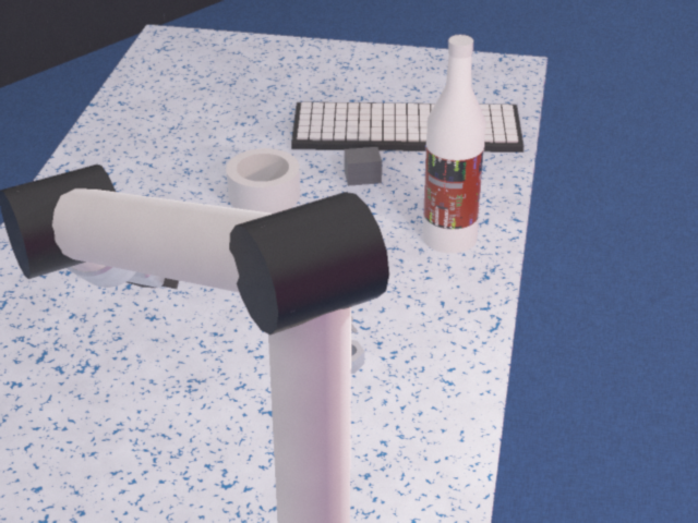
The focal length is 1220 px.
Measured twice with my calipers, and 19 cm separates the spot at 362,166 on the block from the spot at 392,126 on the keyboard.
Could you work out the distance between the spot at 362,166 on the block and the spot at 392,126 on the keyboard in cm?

19 centimeters

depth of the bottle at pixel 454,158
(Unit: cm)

about 199.7 centimeters

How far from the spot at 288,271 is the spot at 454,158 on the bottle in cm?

about 113.7 centimeters

